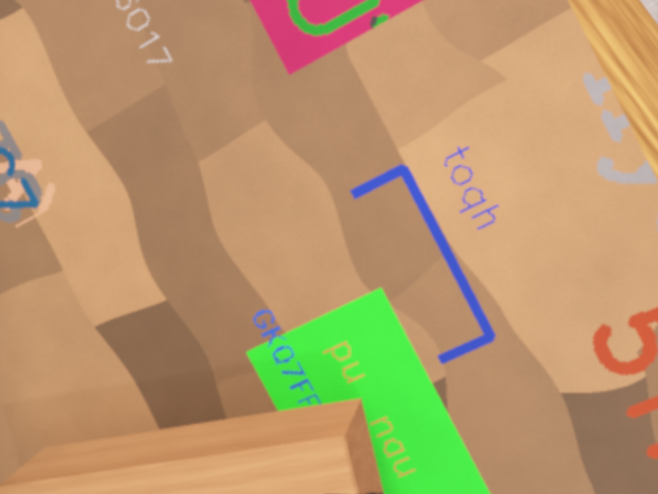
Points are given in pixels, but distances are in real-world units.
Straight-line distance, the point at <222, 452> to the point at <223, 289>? Straight line: 5.3 cm.
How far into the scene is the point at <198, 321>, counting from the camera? Depth: 27.7 cm.
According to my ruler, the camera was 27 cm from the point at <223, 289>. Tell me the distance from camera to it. 27 cm from the camera.
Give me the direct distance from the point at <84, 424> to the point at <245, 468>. Straight line: 7.6 cm.
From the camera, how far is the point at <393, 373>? Depth: 26.3 cm.
